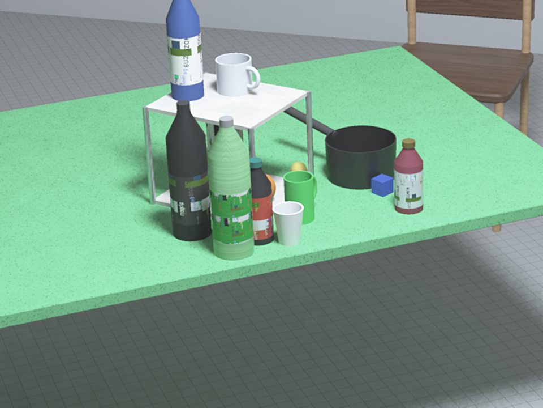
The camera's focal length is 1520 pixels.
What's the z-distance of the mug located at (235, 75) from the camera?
3.46 meters
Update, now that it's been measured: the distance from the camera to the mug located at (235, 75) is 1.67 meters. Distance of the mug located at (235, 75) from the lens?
1.67 meters
